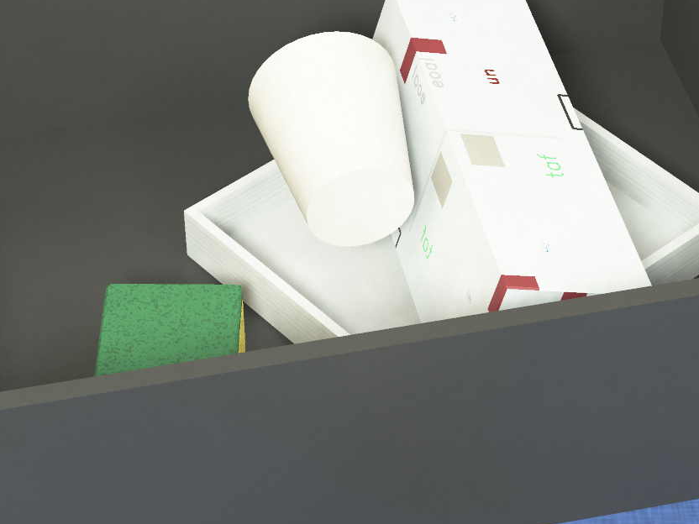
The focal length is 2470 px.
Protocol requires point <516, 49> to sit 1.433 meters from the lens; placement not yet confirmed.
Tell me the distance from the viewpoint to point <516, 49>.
1.11 meters
